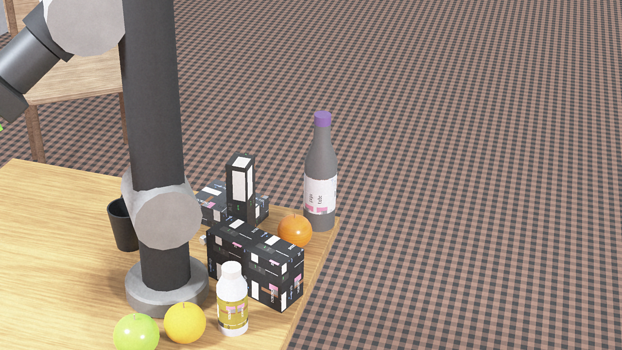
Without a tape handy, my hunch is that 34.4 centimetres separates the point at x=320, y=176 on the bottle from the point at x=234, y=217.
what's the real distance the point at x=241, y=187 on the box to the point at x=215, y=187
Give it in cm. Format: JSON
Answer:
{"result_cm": 19.5}
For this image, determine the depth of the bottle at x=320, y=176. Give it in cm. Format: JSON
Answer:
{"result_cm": 148.5}
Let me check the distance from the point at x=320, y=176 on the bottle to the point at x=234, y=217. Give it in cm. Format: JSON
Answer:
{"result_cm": 17.1}
